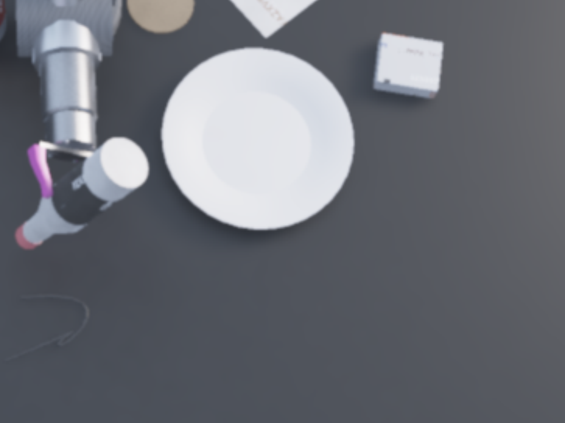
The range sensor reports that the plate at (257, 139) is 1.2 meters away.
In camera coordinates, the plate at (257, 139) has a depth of 1.2 meters.
